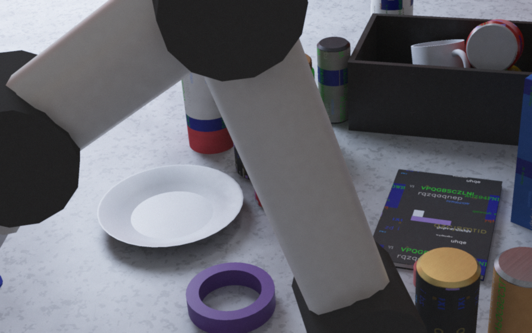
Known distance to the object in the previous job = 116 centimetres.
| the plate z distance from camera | 125 centimetres |
